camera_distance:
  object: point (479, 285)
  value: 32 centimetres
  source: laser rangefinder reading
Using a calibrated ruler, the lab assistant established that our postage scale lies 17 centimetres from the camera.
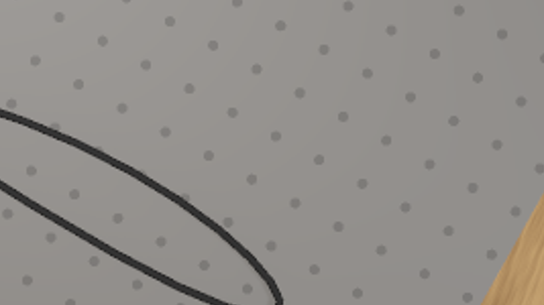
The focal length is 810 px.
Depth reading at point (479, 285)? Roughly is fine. 32 centimetres
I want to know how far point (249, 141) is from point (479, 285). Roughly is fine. about 10 centimetres
